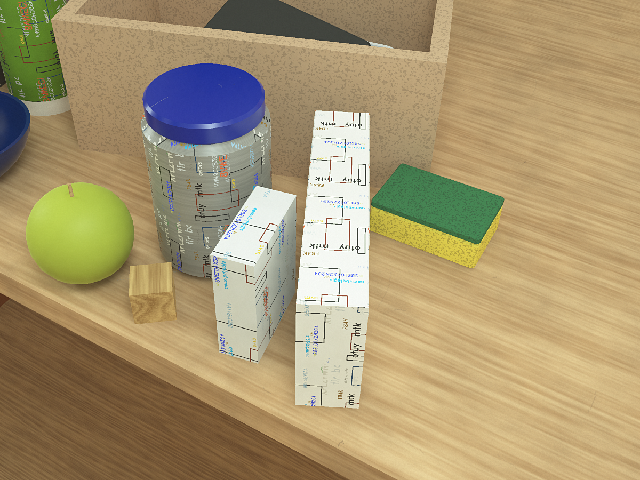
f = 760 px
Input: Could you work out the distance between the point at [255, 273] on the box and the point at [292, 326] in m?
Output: 0.09 m
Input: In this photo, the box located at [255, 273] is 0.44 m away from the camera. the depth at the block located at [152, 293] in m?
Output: 0.5 m
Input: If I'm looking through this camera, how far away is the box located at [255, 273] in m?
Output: 0.44 m
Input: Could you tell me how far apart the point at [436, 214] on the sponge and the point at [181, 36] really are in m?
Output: 0.23 m
